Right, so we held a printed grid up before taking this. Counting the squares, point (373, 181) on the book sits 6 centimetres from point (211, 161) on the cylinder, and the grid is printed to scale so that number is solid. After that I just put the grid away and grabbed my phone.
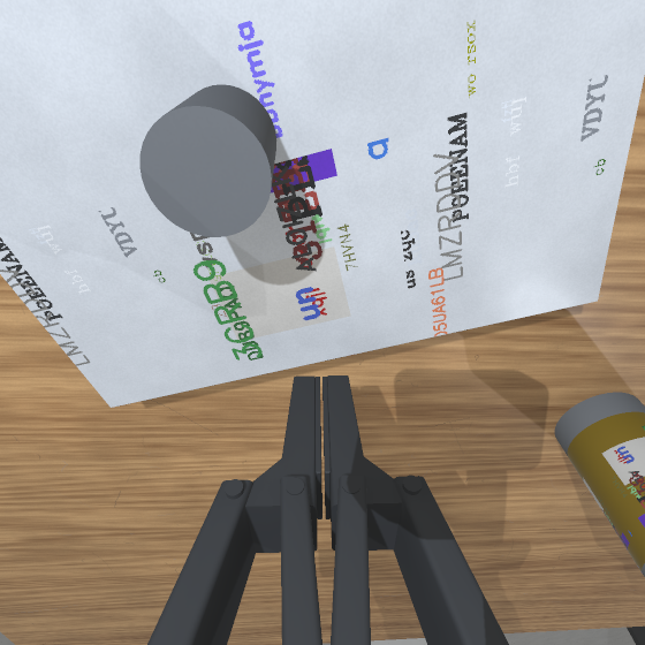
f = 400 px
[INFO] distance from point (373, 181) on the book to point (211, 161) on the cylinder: 6 centimetres
